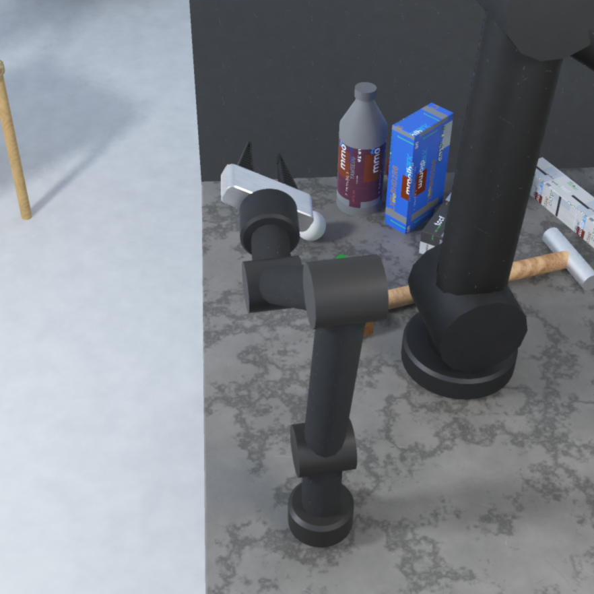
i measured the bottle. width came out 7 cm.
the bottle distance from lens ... 148 cm
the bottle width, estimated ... 7 cm
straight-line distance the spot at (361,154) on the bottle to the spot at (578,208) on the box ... 34 cm
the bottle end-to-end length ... 22 cm
